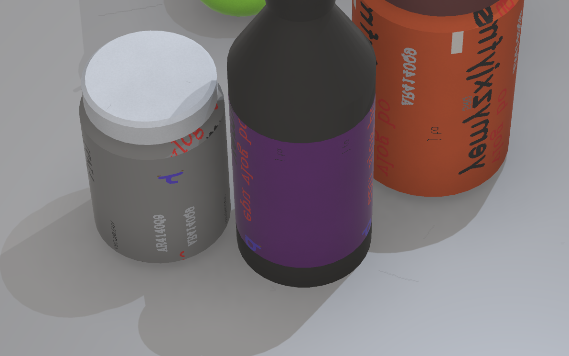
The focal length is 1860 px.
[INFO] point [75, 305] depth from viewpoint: 87.7 cm
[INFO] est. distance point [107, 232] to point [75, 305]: 3.8 cm
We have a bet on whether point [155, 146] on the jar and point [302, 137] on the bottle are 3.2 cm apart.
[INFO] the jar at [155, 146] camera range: 82.9 cm
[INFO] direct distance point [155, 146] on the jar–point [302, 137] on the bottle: 7 cm
